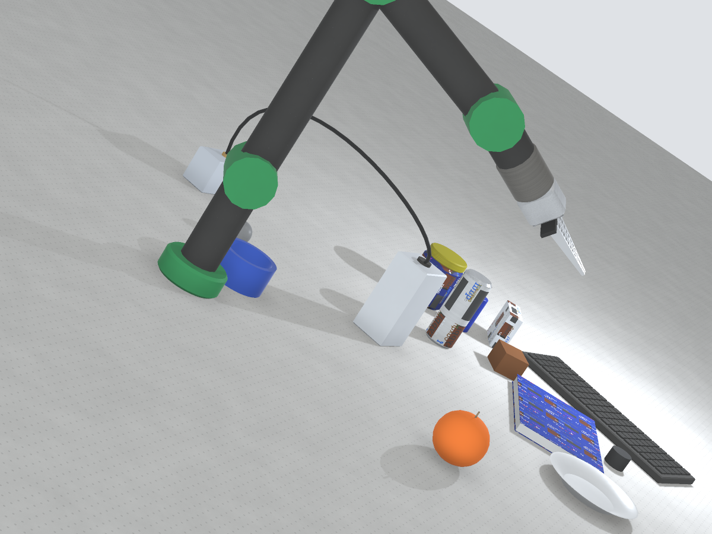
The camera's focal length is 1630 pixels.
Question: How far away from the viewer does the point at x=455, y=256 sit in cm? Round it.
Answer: around 292 centimetres

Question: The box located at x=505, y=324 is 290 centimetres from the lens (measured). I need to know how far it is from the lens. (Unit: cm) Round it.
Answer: 290 centimetres

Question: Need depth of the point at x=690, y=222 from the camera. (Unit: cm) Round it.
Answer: around 555 centimetres

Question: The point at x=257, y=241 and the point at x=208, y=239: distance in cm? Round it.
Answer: around 40 centimetres

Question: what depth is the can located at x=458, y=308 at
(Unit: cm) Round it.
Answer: around 272 centimetres

